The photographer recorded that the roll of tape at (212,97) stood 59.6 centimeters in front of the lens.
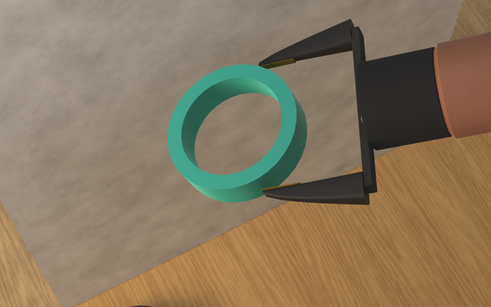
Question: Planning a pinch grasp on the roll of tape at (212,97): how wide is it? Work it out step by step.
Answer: Depth ≈ 59.6 cm (as stated)
Endpoints: (189, 181), (286, 84)
Span in pixels = √((286 - 189)² + (181 - 84)²) = 137 px
Focal length ≈ 1060 px
True span = depth · span in pixels / focal length = 59.6 · 137 / 1060 = 7.7 cm
